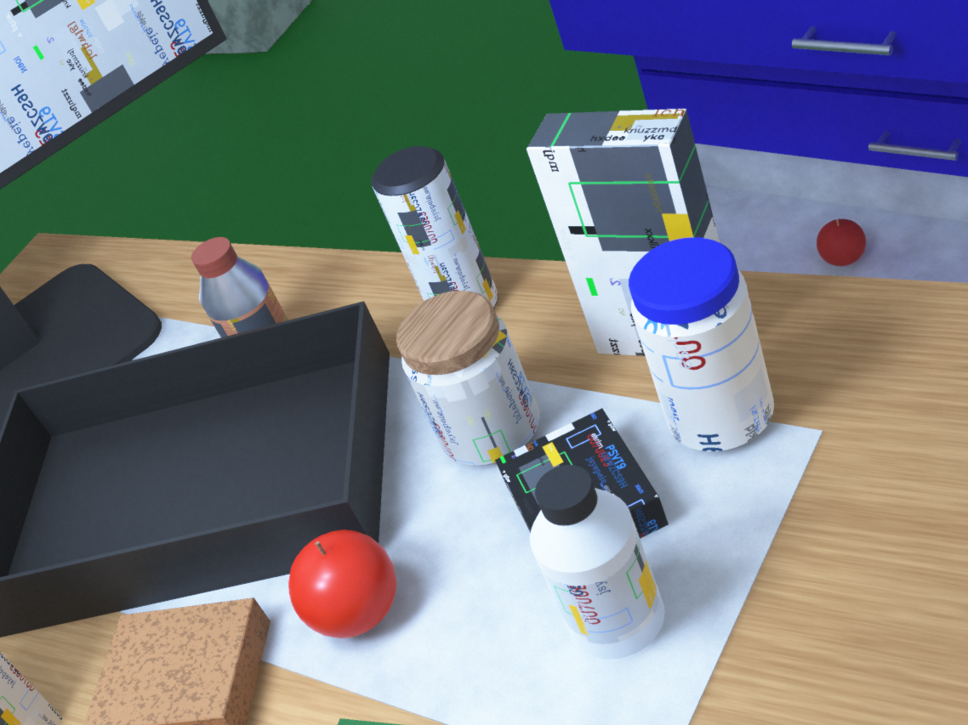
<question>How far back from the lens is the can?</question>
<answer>926 mm.</answer>
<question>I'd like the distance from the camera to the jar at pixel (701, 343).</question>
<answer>762 mm.</answer>
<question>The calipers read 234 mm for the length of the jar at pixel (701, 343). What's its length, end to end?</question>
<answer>234 mm.</answer>
